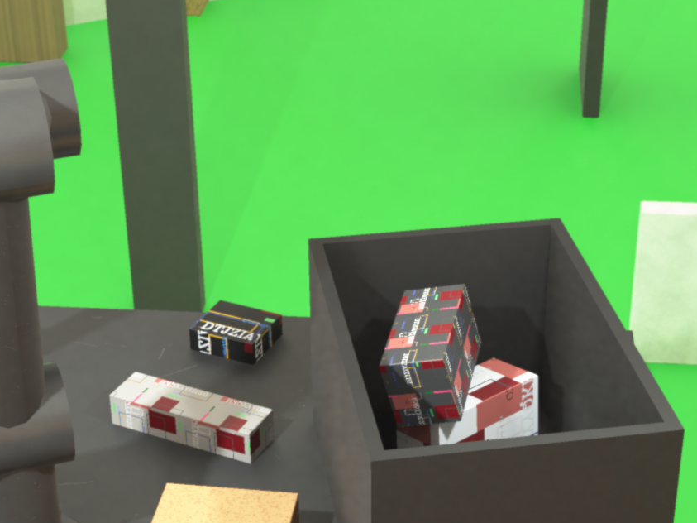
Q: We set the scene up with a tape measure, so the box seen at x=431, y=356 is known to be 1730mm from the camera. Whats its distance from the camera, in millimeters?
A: 1730
